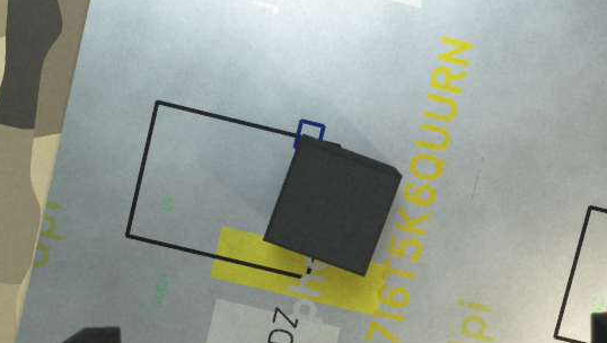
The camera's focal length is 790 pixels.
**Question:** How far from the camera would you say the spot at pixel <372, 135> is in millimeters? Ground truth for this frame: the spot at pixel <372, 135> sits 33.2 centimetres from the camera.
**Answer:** According to the information above, 332 millimetres.

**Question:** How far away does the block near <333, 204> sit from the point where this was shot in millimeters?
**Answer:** The camera is 294 millimetres from the block near <333, 204>.

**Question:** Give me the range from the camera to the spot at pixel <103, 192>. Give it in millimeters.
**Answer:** 338 millimetres.

